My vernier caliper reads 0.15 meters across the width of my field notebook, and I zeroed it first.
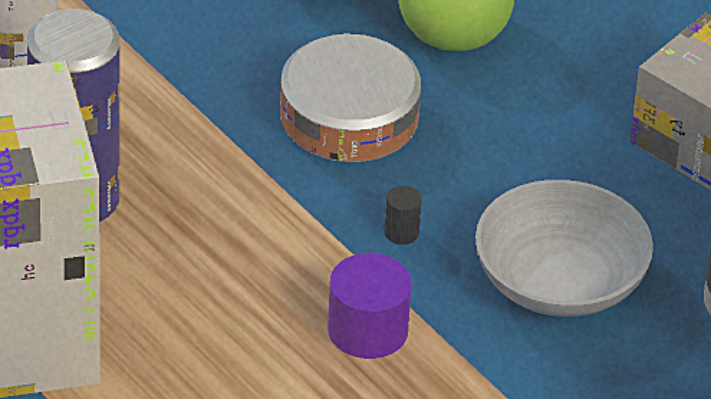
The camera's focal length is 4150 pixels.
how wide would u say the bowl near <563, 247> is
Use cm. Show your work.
Depth: about 244.2 cm
Endpoints: (477, 248), (652, 248)
Apparent span = 652 - 477 = 175 px
True span = depth * apparent span / focal length = 244.2 * 175 / 4150 = 10.3 cm
